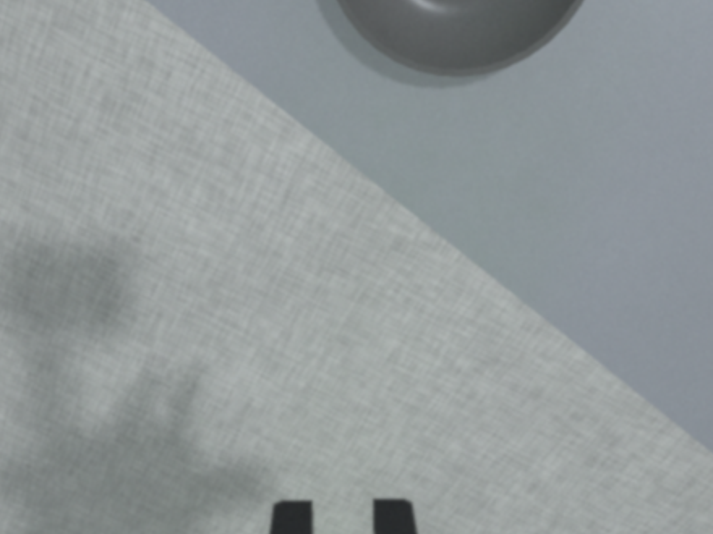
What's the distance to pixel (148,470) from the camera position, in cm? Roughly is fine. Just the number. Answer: 50
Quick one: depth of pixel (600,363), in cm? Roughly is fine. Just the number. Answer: 43
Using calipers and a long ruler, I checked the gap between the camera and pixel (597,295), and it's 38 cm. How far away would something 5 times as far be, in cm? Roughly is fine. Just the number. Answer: 190
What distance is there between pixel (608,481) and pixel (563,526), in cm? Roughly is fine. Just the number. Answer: 4
